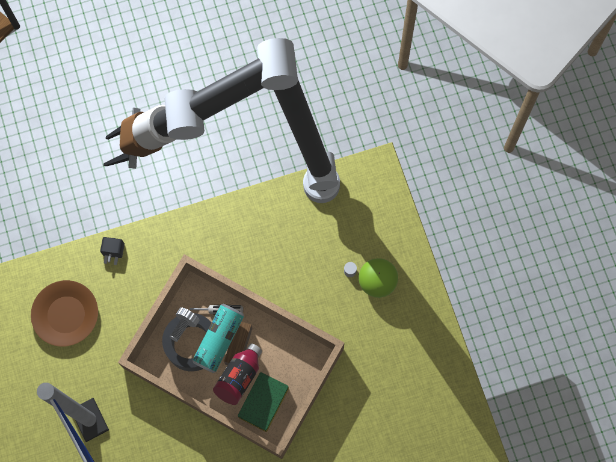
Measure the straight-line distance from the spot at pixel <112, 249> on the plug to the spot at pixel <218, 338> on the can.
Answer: 0.32 m
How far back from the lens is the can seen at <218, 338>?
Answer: Maybe 2.37 m.
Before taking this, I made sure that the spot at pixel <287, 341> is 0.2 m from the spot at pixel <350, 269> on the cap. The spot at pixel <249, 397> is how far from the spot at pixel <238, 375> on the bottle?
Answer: Straight line: 0.08 m.
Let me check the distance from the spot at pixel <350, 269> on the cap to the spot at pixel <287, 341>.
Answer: I get 0.2 m.
